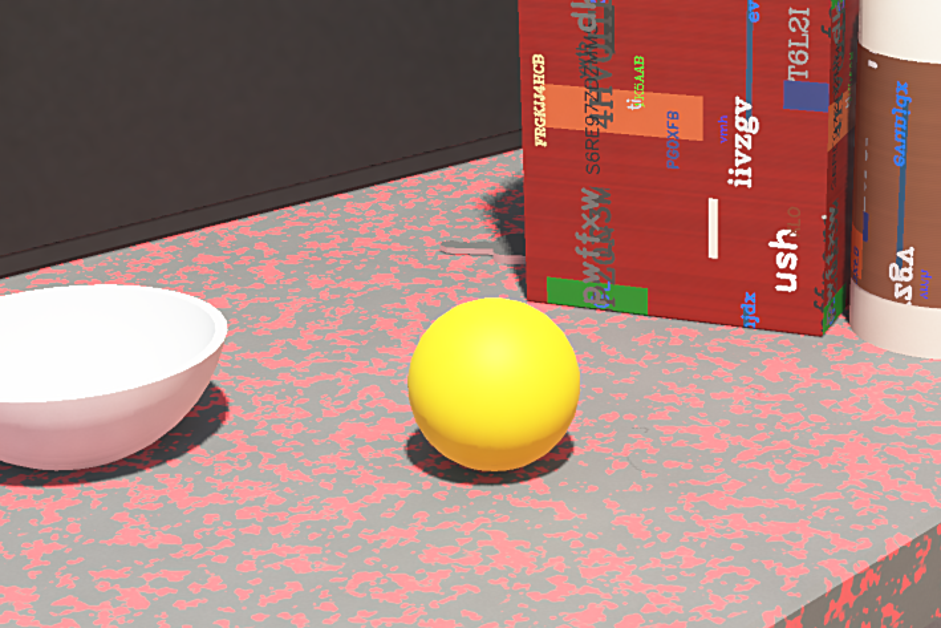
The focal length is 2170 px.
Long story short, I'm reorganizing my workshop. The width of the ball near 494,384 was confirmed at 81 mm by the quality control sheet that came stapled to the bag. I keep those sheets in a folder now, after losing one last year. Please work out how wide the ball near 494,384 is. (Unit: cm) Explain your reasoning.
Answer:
Real span = 8.1 cm (given)
Answer: 8.1 cm
